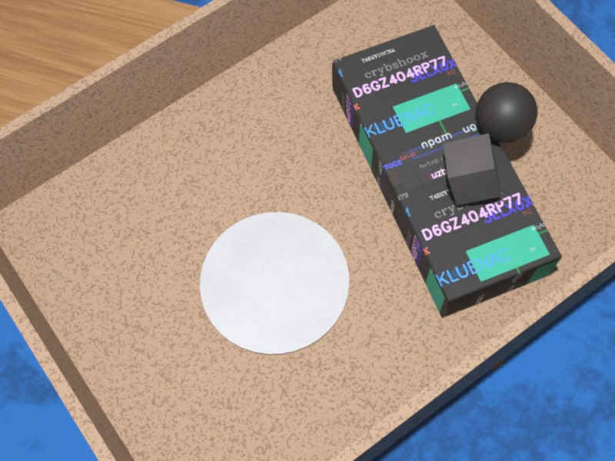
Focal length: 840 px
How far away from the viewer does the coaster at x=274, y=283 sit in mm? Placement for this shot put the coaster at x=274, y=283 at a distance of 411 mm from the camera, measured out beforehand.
411 mm
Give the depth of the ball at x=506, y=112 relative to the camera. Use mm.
about 387 mm
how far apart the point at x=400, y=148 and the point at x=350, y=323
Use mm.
about 88 mm
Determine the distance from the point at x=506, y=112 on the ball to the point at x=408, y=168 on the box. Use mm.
about 53 mm
